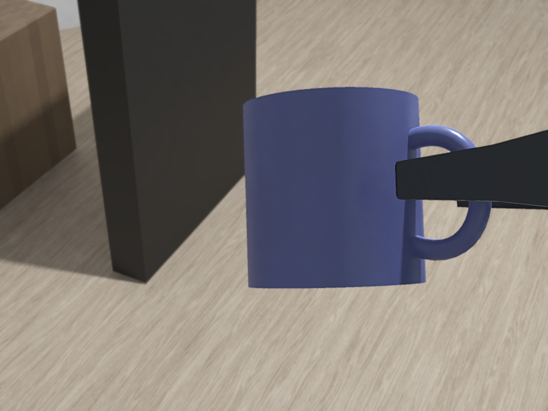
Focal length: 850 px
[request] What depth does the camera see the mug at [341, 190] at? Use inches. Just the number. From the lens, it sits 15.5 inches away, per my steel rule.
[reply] 15.5
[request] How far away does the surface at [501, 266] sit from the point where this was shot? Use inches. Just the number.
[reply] 69
